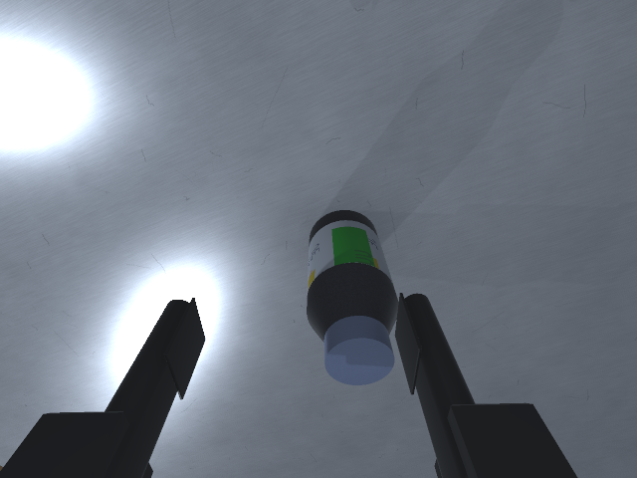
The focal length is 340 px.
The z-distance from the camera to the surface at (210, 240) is 23.2 cm.
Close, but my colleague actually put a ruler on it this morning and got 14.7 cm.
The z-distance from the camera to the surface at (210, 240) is 14.7 cm.
